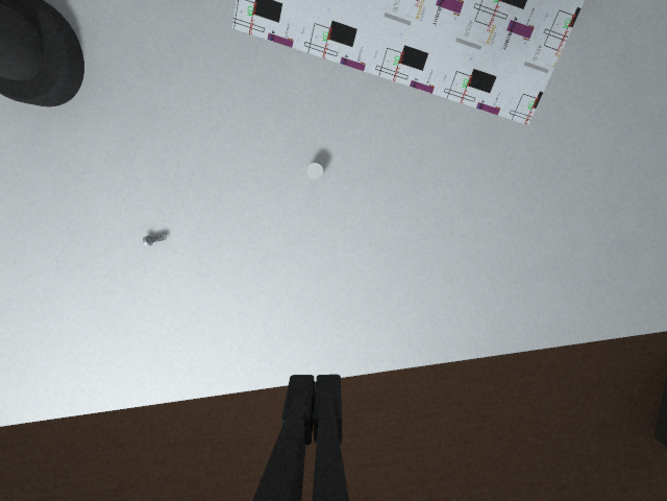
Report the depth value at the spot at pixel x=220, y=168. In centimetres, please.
29.1
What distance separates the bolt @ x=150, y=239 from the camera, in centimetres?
30.5
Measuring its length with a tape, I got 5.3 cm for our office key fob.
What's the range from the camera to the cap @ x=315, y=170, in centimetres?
27.7
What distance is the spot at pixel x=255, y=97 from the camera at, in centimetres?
27.1
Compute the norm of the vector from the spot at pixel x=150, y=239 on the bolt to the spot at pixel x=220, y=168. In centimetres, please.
11
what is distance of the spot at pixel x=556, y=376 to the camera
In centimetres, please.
113.2
